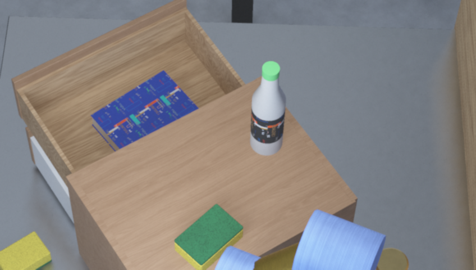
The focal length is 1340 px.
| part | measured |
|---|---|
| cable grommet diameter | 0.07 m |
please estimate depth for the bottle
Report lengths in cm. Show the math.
Real size ≈ 5.8 cm
Edges: (251, 107), (284, 109)
Size in pixels = √((284 − 251)² + (109 − 107)²) = 33 px
Depth = focal length × real size ÷ size in pixels = 1340 × 5.8 ÷ 33 = 235.5 cm
